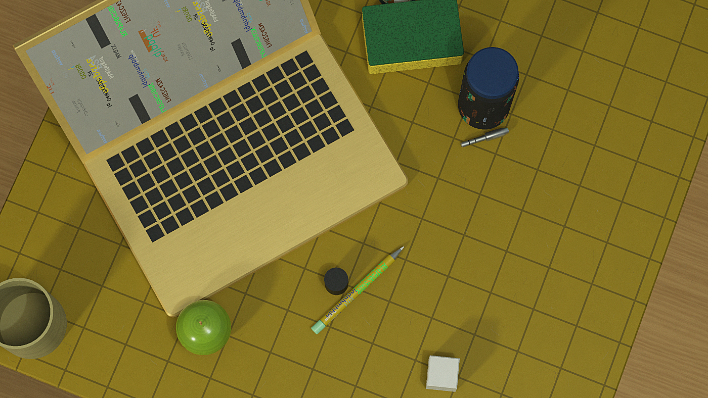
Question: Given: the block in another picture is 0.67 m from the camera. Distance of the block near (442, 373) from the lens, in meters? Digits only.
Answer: 1.73

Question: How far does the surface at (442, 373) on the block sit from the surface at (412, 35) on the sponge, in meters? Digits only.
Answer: 0.39

